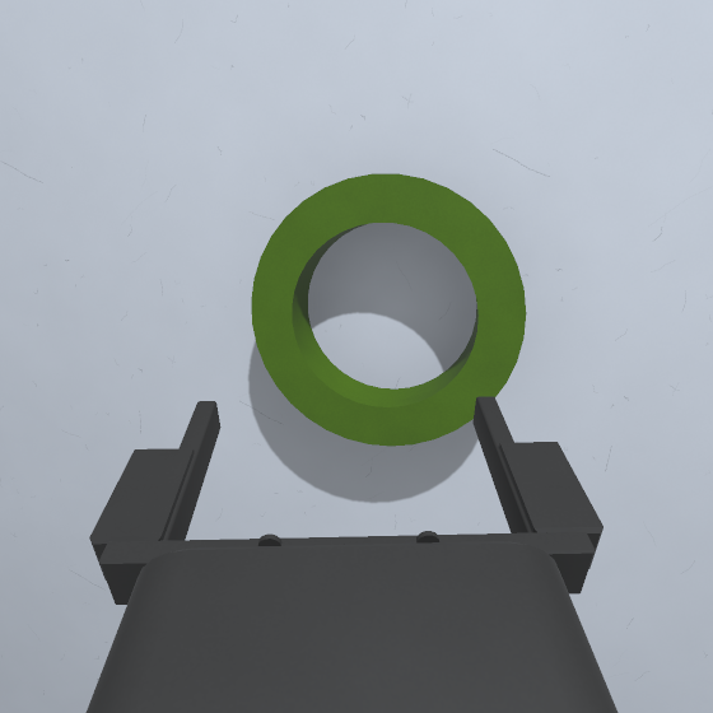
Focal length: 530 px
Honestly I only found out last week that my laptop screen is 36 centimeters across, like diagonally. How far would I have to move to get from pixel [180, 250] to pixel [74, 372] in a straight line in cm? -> 9.2
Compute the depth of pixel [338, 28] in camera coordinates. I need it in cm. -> 21.1
